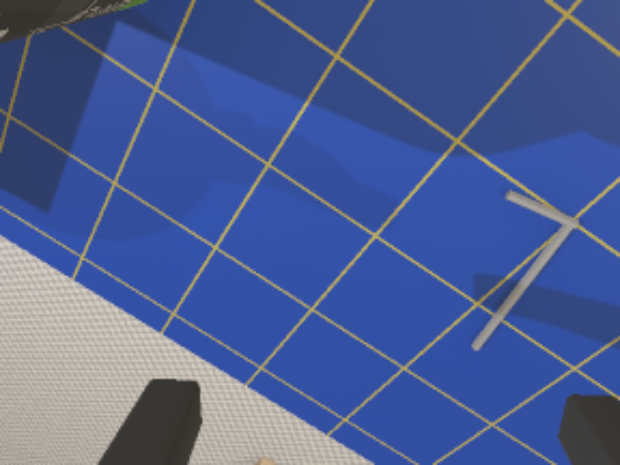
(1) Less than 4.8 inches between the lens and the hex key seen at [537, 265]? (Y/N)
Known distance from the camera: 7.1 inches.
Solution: N
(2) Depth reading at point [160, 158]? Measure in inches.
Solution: It's 7.9 inches away.
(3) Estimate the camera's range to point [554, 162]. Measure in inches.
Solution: 6.4 inches from the camera.
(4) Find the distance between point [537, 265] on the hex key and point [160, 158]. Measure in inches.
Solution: I get 5.8 inches.
